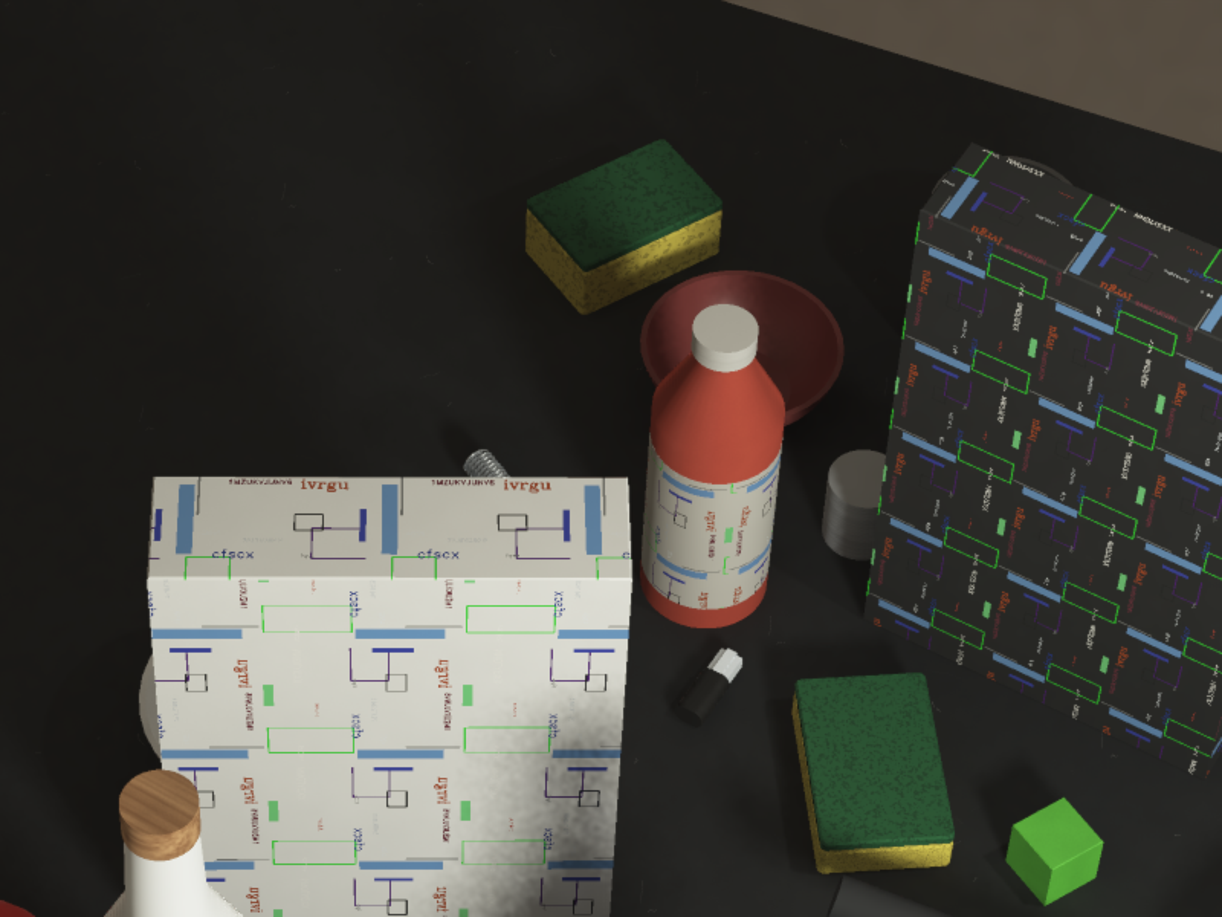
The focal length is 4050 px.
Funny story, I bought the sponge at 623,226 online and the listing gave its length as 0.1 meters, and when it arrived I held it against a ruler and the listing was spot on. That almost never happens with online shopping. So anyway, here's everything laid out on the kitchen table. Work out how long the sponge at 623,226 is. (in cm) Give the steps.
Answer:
Actual size ≈ 10.0 cm (your figure)
No estimate is needed, so the answer is 10.0 cm.
